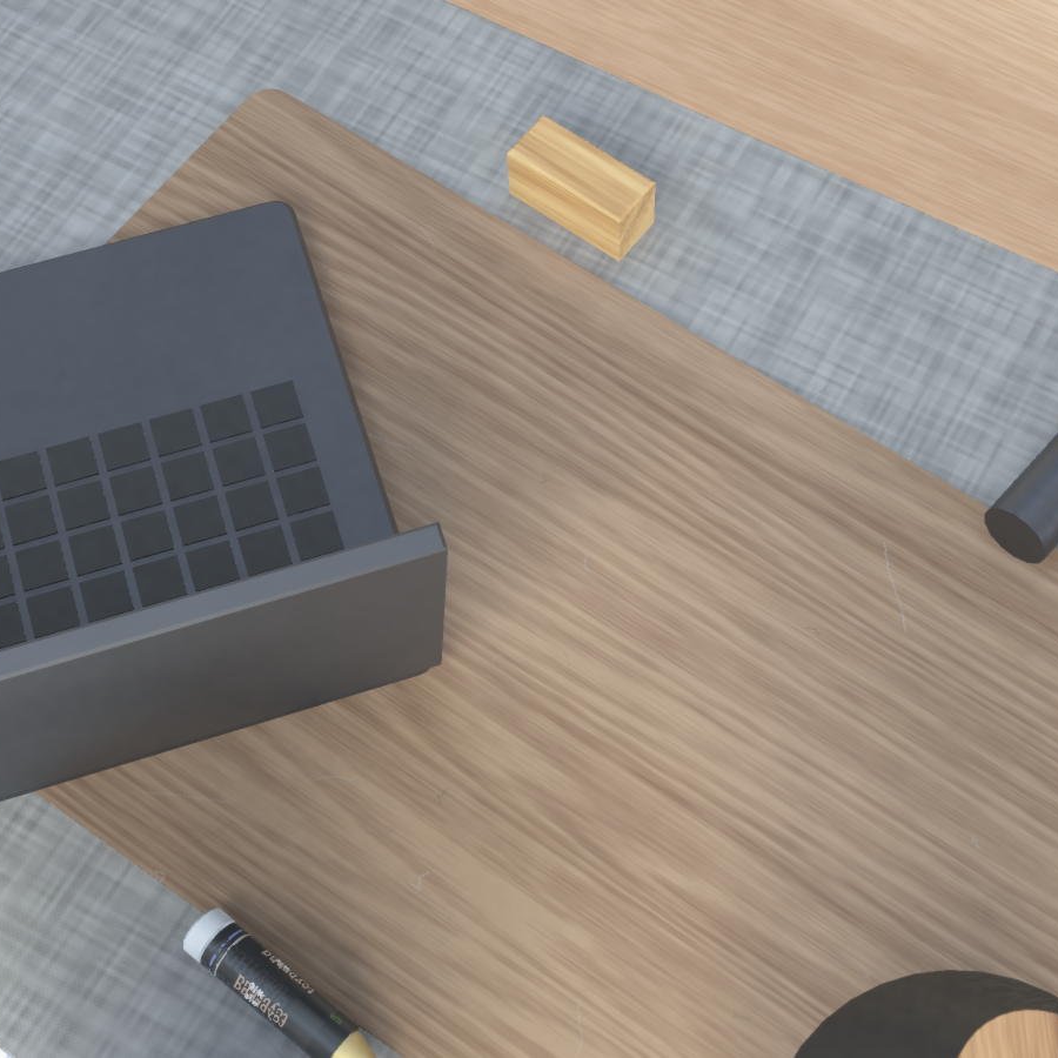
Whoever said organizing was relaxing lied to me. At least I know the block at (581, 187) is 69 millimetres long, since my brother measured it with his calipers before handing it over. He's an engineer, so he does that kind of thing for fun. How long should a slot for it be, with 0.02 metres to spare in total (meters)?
0.089 metres

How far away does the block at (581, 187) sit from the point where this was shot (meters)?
About 0.933 metres

